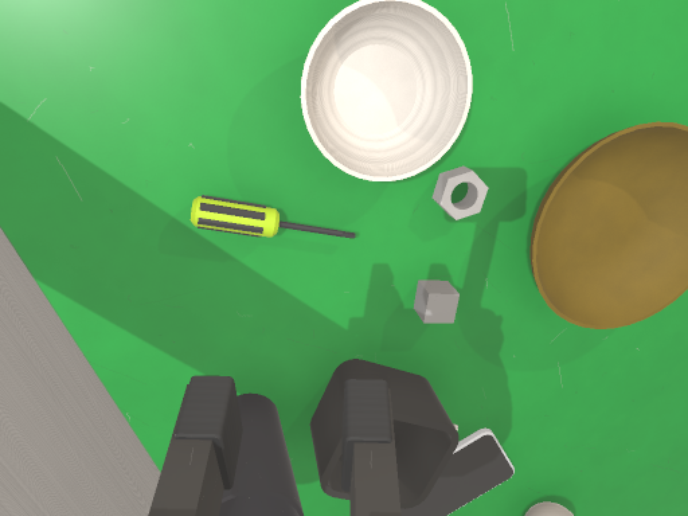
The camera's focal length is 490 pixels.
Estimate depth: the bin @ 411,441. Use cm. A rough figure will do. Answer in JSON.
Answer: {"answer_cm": 43}
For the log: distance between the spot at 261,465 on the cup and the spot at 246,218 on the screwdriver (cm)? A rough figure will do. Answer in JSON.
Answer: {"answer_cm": 16}
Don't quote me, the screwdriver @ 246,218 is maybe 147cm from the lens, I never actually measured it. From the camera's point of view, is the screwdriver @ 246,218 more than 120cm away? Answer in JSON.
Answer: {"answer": false}
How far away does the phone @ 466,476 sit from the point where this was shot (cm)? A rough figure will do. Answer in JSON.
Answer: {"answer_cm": 47}
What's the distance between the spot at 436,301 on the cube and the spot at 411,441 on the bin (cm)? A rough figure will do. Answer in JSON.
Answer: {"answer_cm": 14}
